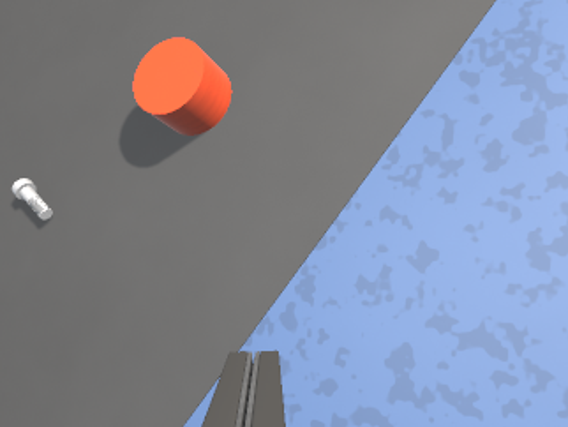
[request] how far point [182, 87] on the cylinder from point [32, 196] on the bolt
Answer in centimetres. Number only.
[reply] 9.4
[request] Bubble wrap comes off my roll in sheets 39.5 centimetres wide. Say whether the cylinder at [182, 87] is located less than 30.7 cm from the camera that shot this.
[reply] Yes
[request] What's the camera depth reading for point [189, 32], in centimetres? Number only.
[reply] 23.8
